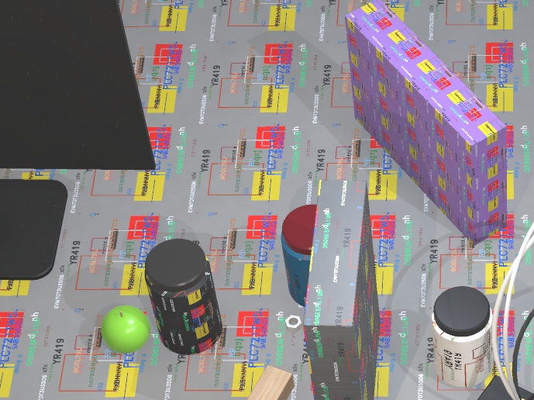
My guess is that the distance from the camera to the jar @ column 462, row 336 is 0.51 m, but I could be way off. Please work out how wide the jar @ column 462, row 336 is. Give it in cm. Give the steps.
Distance from the camera ≈ 238.4 cm
Opposite edges: (432, 336), (490, 336)
Size in the image = 490 - 432 = 58 px
Focal length ≈ 1920 px
Physical size = distance from the camera · size in the image / focal length = 238.4 · 58 / 1920 = 7.2 cm
